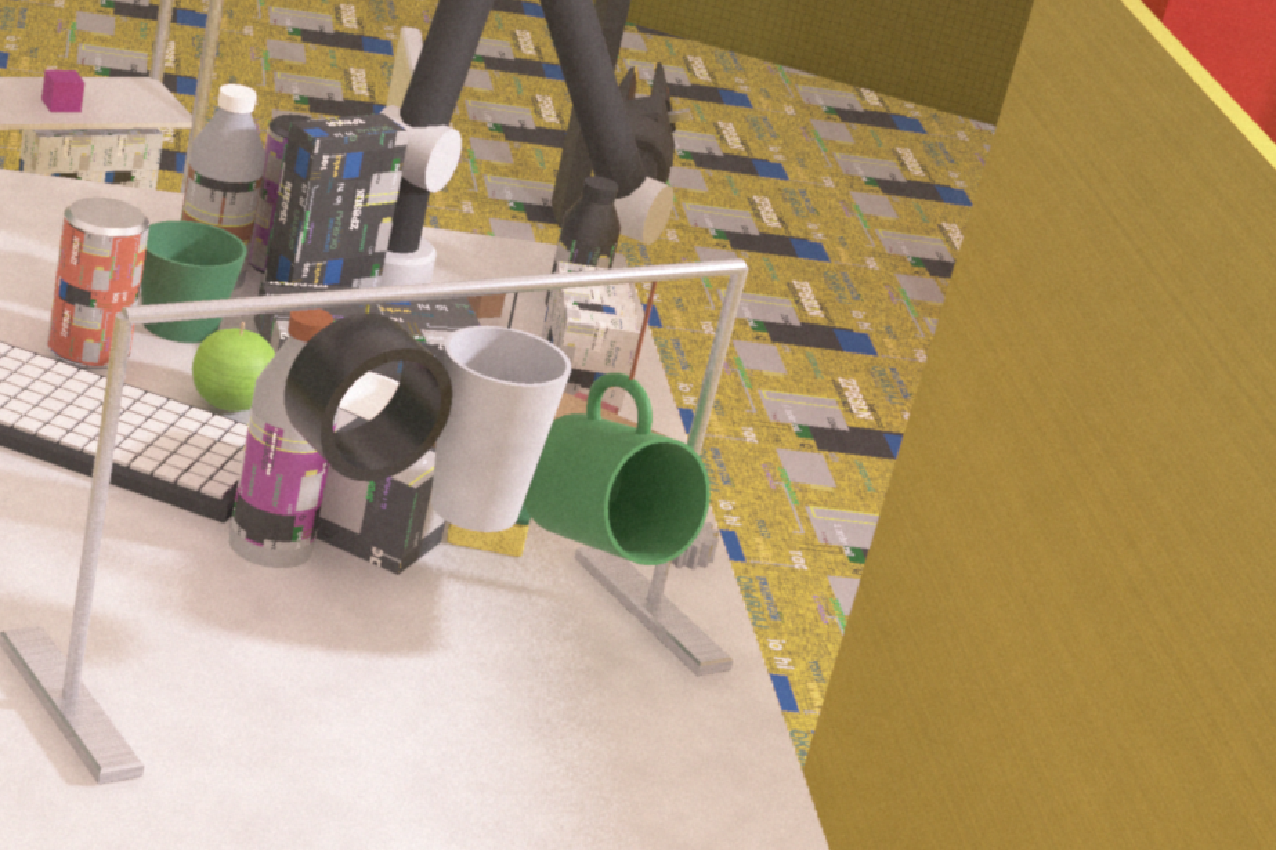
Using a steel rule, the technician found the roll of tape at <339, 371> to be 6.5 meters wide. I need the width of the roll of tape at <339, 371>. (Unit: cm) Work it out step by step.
6.5 meters can't be right, so I'll go by the picture.
Depth: about 164.7 cm
Endpoints: (310, 339), (425, 454)
Apparent span = sqrt((425 - 310)^2 + (454 - 339)^2) = 163 px
Focal length: about 2670 px
Physical span = depth * apparent span / focal length = 164.7 * 163 / 2670 = 10.1 cm
